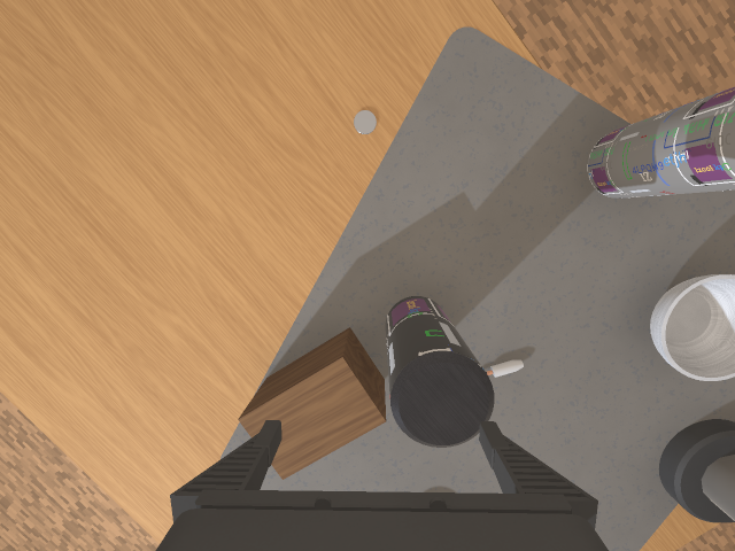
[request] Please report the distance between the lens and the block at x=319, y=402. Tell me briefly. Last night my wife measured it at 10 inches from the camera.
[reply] Depth: 10 inches.
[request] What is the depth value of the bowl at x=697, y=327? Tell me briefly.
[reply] 11.9 inches from the camera.
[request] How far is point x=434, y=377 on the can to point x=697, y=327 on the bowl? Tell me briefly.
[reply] I get 10.9 inches.
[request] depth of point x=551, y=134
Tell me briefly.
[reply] It's 11.2 inches away.
